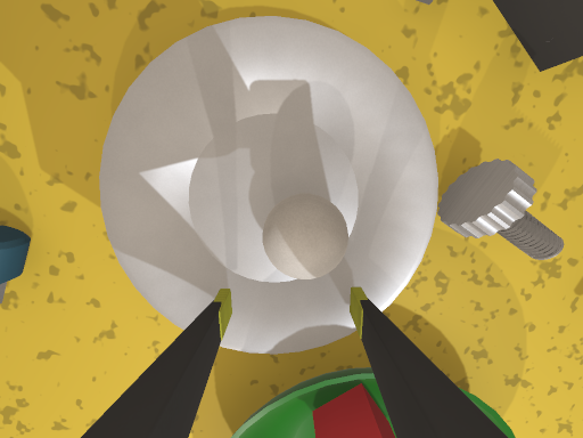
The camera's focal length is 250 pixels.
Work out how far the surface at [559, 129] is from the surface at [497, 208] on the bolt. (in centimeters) 8.1 cm.
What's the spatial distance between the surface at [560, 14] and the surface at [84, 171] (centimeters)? 23.4 cm.
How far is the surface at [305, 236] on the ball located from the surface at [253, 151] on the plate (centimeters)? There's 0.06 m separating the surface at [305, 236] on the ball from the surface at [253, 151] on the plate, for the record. 6 cm.
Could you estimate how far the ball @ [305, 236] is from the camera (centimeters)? 10 cm.
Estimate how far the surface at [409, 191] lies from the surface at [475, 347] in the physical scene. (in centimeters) 12.6 cm.
